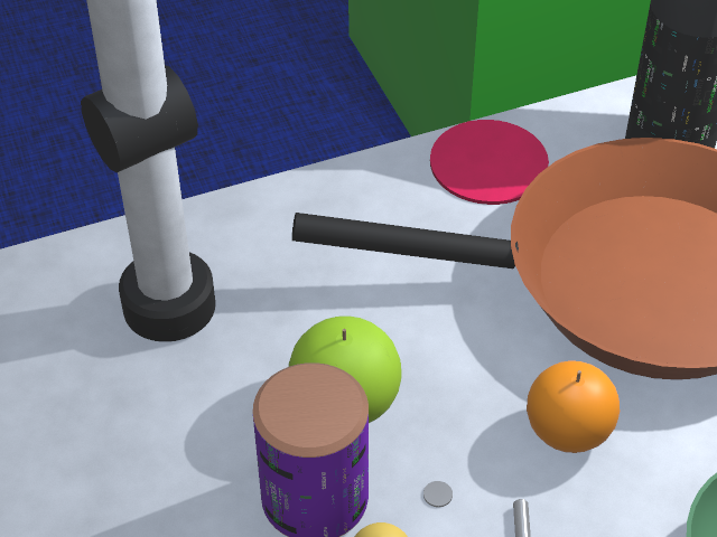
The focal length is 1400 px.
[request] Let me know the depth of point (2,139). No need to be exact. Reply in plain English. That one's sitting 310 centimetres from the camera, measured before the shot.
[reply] That's 310 centimetres.
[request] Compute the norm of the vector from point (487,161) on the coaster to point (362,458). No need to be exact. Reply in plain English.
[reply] It comes to 46 centimetres.
